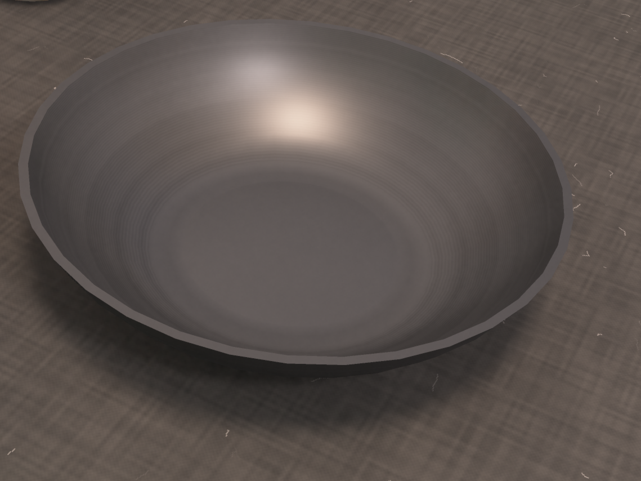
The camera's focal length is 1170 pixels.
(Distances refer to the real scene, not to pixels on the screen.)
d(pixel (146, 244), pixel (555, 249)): 136 mm.
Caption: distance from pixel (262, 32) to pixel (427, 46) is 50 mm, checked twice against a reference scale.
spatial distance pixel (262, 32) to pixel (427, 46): 50 mm.
